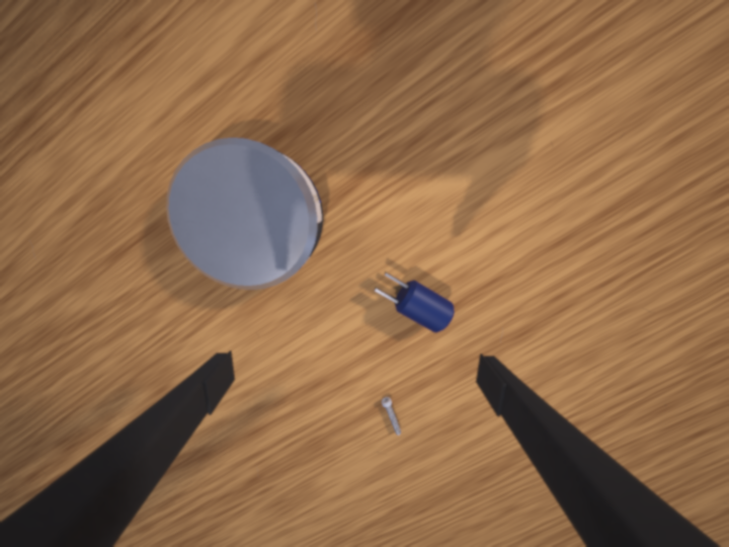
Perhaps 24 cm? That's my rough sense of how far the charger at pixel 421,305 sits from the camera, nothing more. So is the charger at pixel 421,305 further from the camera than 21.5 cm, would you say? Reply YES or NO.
NO.

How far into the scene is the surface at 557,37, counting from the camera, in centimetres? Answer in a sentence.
In camera coordinates, the surface at 557,37 has a depth of 16.1 cm.

